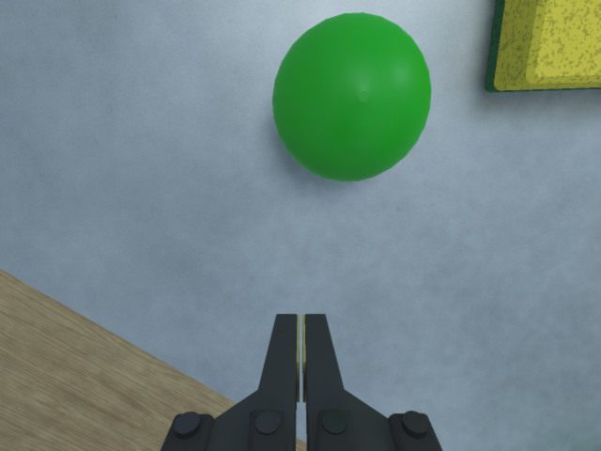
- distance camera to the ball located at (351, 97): 87 millimeters.
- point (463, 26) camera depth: 132 millimeters.
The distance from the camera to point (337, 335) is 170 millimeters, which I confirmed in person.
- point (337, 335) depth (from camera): 170 millimeters.
